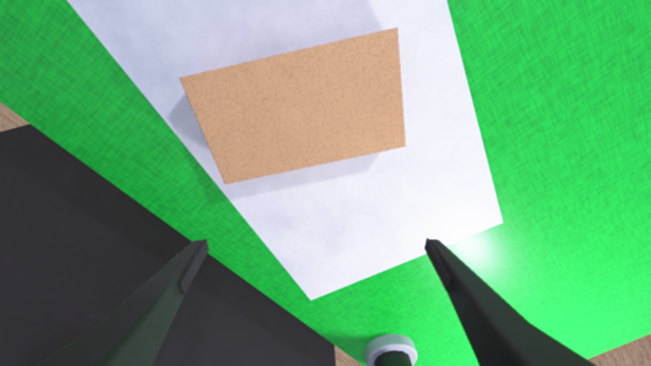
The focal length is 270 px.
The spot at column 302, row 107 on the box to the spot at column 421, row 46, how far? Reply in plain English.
The direct distance between the spot at column 302, row 107 on the box and the spot at column 421, row 46 works out to 0.134 metres.
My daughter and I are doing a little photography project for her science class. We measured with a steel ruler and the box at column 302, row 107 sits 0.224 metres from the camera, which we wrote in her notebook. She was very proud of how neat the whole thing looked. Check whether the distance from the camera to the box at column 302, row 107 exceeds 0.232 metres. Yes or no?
No
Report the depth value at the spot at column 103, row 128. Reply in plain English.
Relative to the camera, the spot at column 103, row 128 sits at a depth of 0.269 metres.
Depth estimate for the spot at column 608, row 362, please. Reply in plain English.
The range from the camera to the spot at column 608, row 362 is 1.722 metres.
